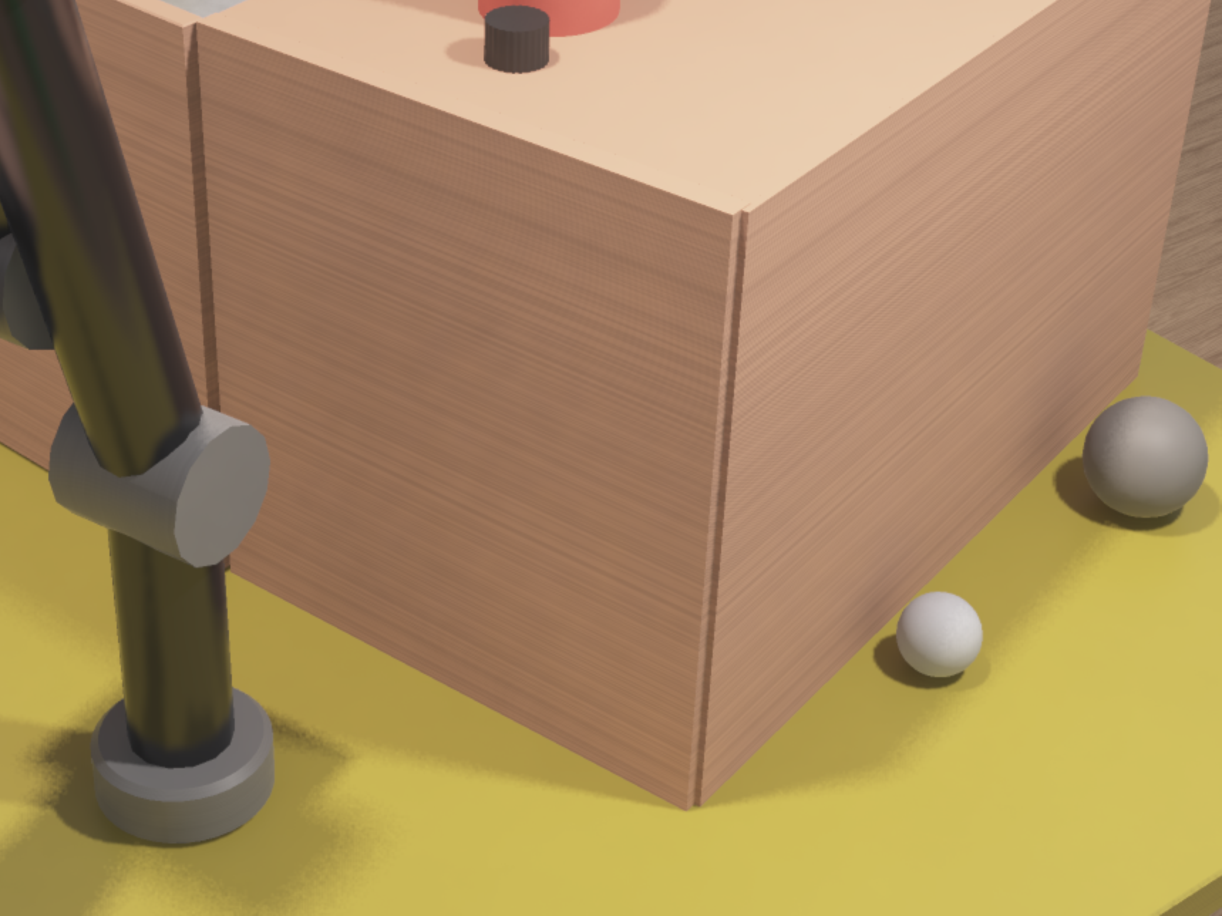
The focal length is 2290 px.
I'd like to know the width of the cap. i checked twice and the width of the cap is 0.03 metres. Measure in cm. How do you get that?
True size = 3.0 cm, as given
There's nothing to calculate: the width is 3.0 cm.
